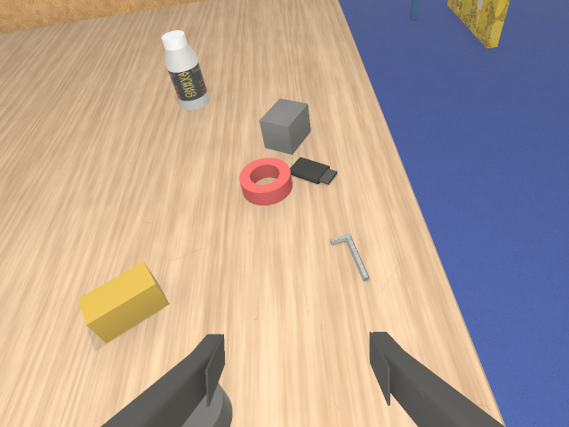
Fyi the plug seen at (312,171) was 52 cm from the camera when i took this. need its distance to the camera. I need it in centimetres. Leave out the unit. 52
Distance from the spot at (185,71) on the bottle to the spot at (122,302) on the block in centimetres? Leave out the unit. 40.9
